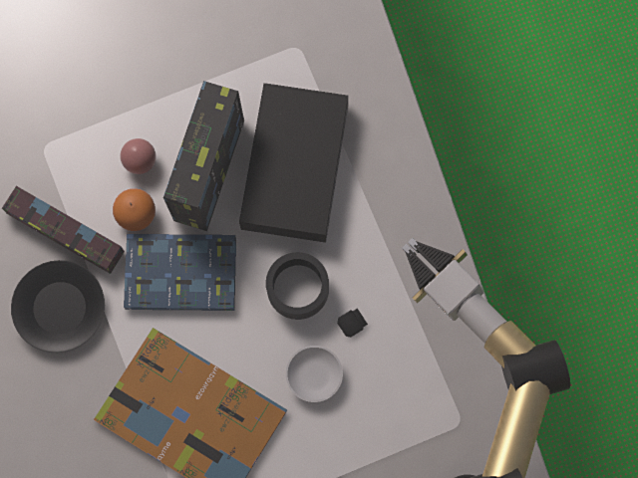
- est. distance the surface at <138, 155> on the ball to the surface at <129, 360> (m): 0.32
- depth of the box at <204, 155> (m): 2.19
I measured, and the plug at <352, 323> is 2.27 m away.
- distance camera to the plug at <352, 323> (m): 2.27
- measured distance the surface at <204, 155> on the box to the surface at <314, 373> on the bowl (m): 0.38
